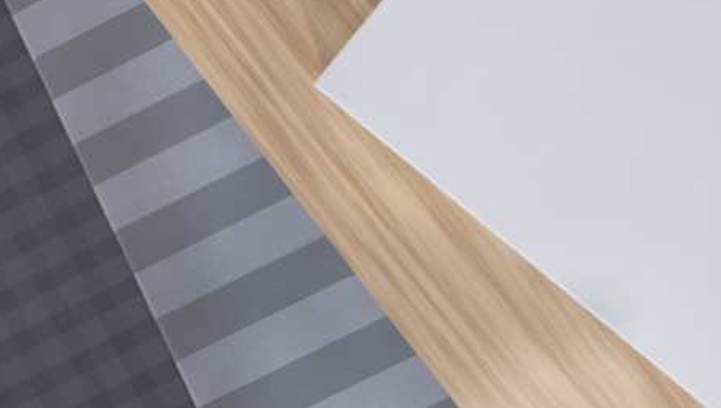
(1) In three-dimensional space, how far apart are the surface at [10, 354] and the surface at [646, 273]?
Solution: about 950 millimetres
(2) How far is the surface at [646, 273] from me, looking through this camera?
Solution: about 280 millimetres
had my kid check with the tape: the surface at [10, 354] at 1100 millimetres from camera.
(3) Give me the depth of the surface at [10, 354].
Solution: 1100 millimetres
